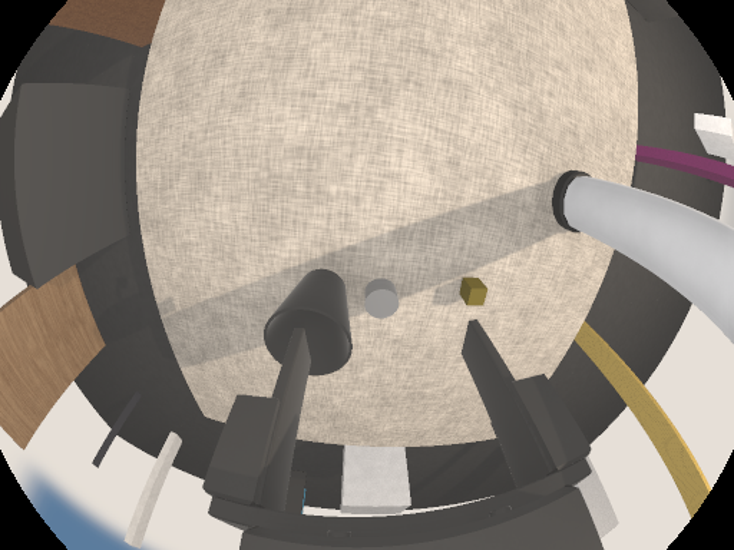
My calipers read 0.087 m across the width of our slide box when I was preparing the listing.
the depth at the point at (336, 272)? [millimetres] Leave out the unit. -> 318
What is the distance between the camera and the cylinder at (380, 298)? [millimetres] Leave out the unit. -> 300
